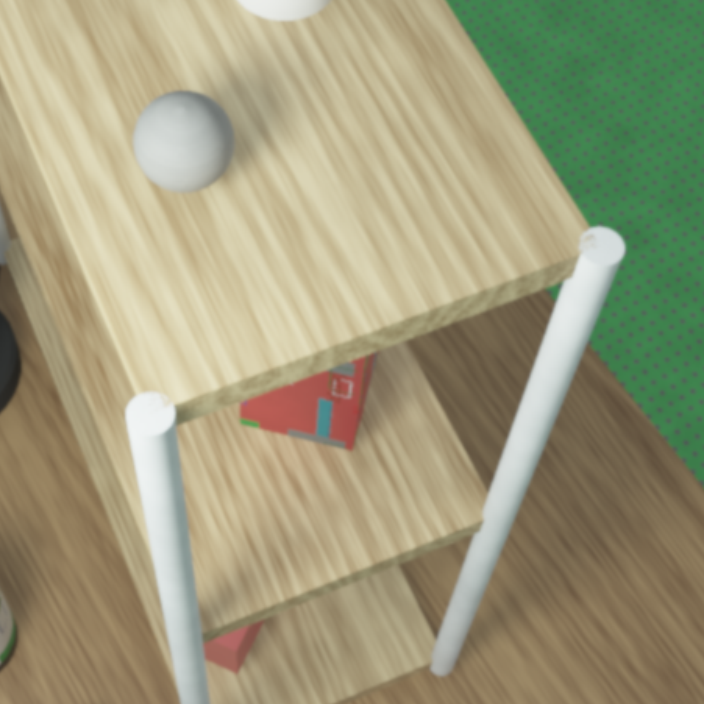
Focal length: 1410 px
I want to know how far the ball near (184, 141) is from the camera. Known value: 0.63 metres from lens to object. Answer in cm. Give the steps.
Depth = 63.0 cm (from the question)
Answer: 63.0 cm
